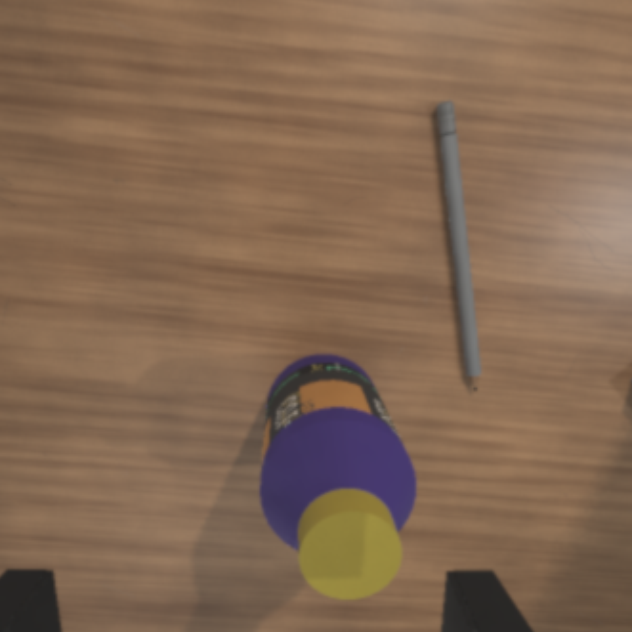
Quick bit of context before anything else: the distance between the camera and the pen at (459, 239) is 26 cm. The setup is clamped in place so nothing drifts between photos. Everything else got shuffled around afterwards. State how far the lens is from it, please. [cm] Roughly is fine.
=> 26 cm
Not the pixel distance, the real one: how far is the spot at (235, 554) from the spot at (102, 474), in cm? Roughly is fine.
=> Approx. 8 cm
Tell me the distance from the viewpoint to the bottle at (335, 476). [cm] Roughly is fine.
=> Approx. 17 cm
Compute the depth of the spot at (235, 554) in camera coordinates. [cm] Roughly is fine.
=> Approx. 29 cm
